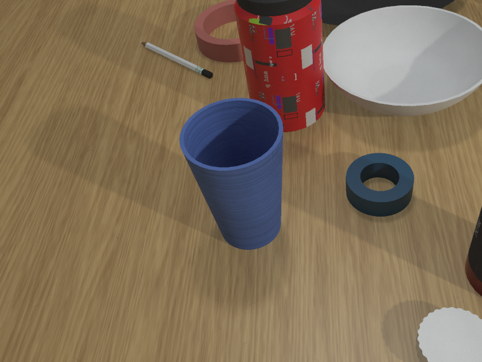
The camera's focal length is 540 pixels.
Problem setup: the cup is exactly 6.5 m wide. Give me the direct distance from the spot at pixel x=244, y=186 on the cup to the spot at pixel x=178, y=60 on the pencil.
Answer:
30.4 cm
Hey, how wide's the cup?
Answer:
Roughly 6.5 cm. The 6.5 m figure must have the wrong number or unit.
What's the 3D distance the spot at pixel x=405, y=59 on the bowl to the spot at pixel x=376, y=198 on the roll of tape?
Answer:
20.8 cm
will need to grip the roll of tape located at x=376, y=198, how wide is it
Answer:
5.4 cm
